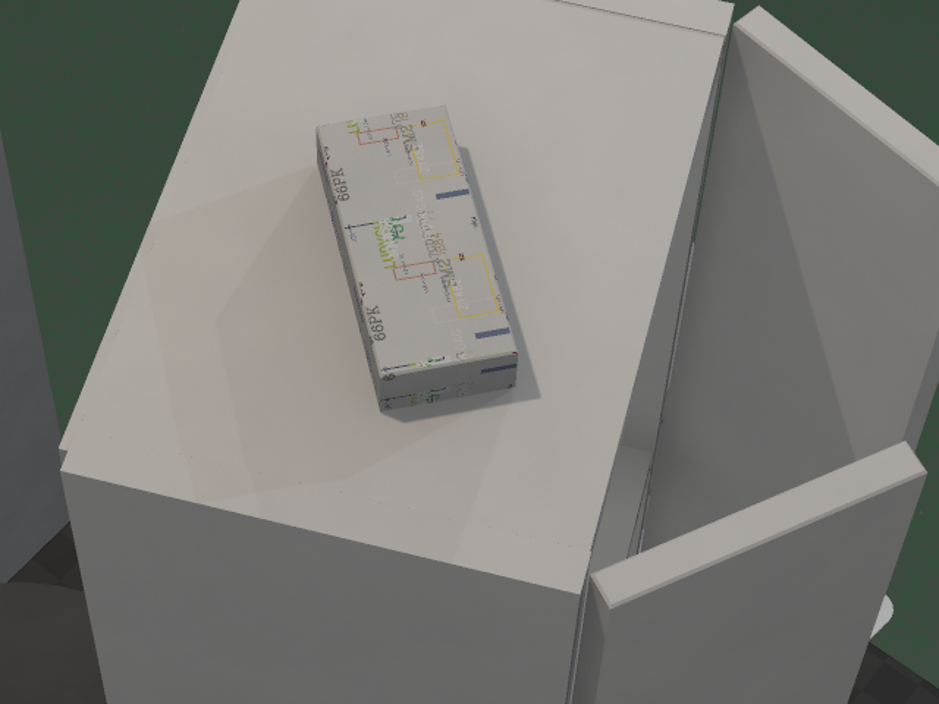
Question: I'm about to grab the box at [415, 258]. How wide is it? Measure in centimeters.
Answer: 4.9 centimeters.

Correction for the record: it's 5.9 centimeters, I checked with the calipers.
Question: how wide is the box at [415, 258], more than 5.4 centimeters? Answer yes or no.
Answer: Yes.

